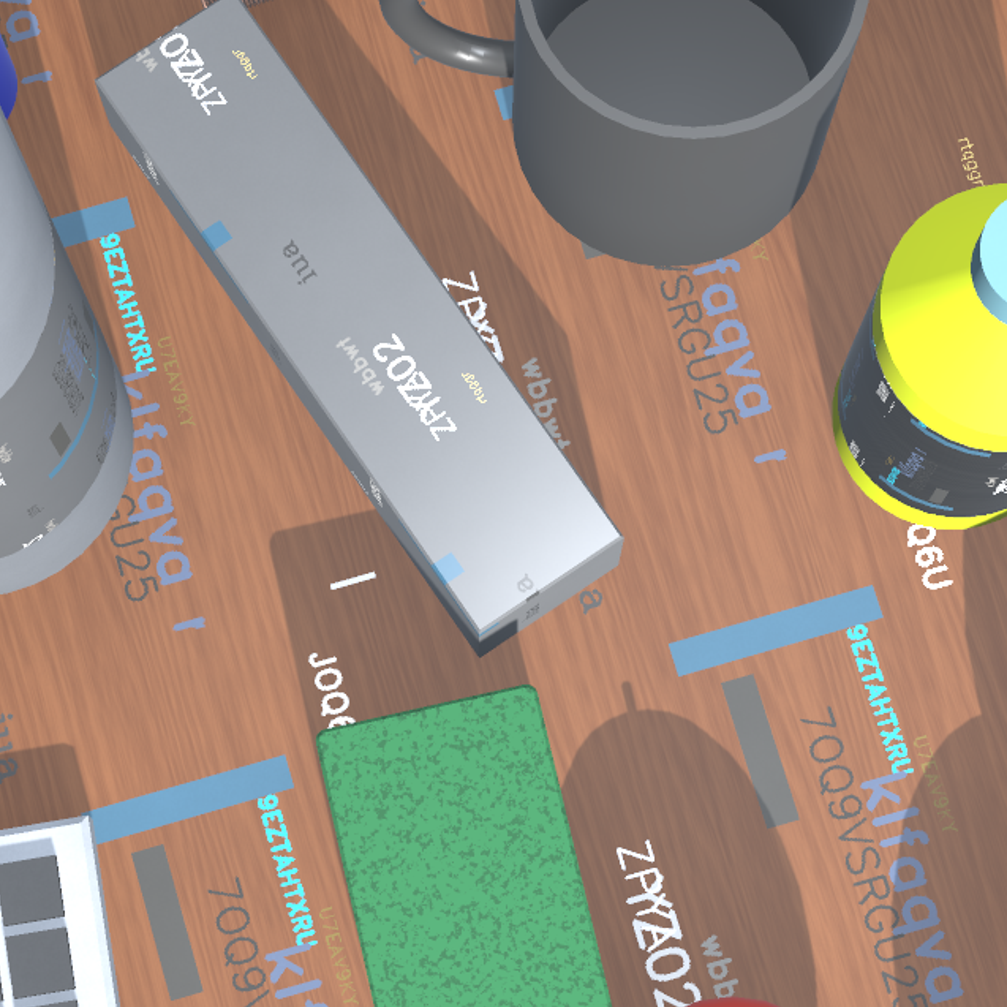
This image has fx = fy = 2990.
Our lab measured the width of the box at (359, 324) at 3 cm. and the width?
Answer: 3 cm.
